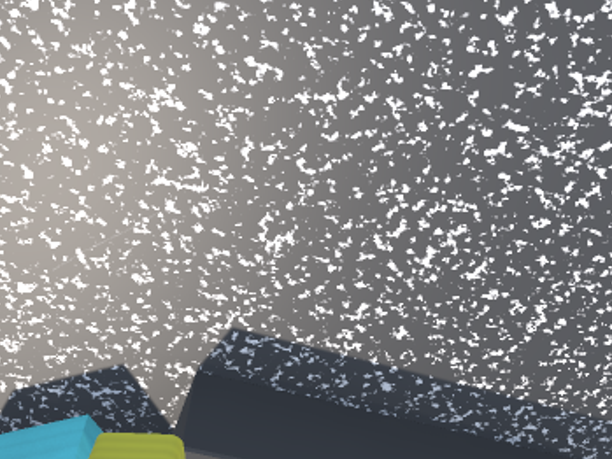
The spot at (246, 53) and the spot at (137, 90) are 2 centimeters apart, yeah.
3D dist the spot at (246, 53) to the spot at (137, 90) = 2 centimeters.
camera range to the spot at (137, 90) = 16.1 centimeters.
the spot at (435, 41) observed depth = 15.1 centimeters.
